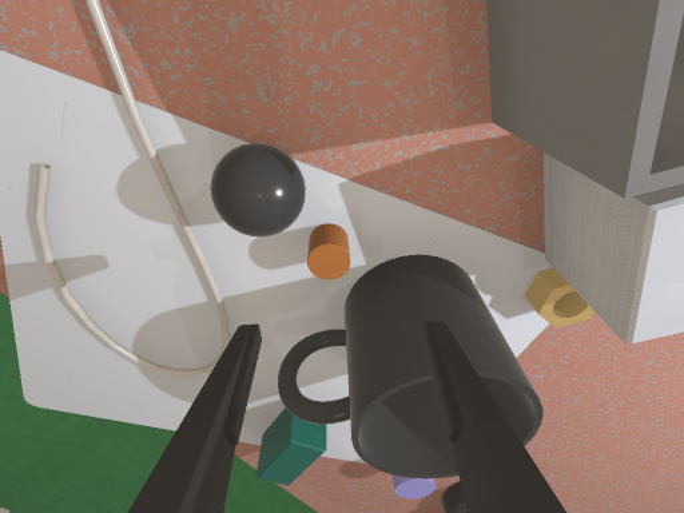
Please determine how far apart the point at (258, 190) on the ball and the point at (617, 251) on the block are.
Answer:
Around 0.138 m.
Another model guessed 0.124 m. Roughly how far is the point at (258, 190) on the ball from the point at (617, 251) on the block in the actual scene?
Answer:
Around 0.138 m.
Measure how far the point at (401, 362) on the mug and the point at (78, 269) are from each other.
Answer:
Around 0.183 m.
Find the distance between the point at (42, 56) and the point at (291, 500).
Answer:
Around 2.76 m.
